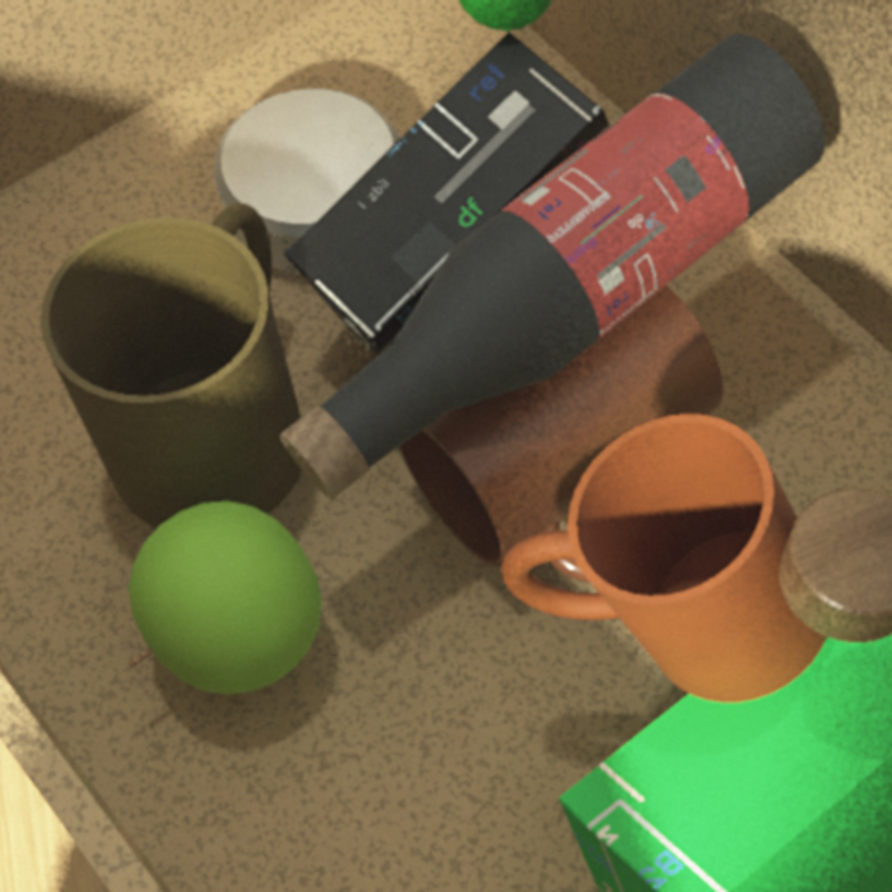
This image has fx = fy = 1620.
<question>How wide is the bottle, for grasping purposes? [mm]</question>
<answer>58</answer>
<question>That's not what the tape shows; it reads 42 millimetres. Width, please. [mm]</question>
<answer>42</answer>
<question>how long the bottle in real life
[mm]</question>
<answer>169</answer>
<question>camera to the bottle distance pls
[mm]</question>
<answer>419</answer>
